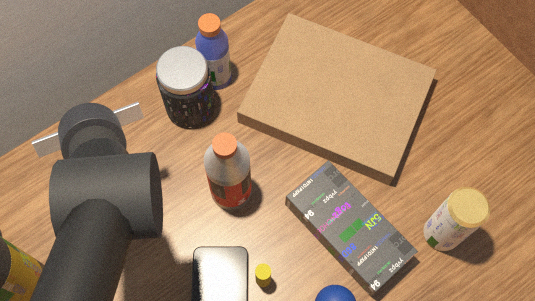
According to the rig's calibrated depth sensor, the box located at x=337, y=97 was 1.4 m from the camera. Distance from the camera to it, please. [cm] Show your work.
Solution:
Distance ≈ 140.0 cm, as given
There's nothing to calculate: the depth is 140.0 cm.
